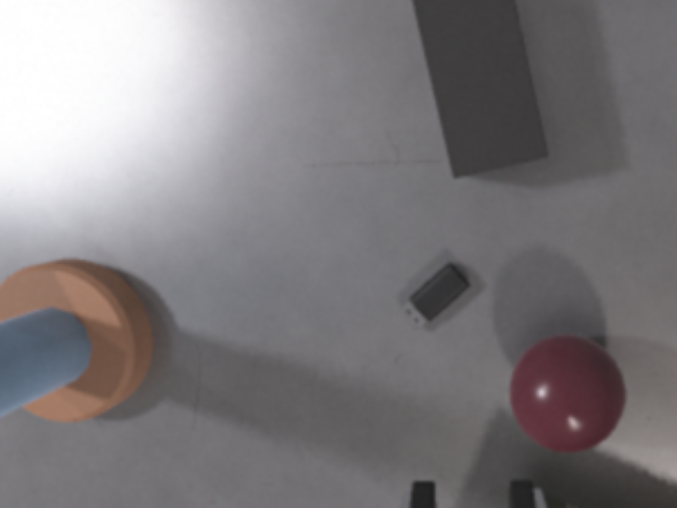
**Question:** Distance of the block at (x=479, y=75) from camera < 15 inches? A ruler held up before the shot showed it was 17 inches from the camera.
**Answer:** No

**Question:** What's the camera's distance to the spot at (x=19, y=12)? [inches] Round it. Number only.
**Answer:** 23

